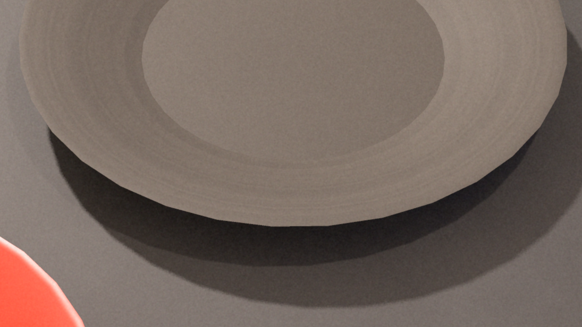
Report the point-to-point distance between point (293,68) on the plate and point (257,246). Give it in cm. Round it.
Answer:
8 centimeters
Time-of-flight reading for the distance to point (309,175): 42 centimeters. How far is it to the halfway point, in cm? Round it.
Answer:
21 centimeters
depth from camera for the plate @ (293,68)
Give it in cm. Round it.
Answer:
46 centimeters
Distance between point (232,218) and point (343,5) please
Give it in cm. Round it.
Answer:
13 centimeters
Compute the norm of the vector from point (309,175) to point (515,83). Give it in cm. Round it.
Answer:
9 centimeters
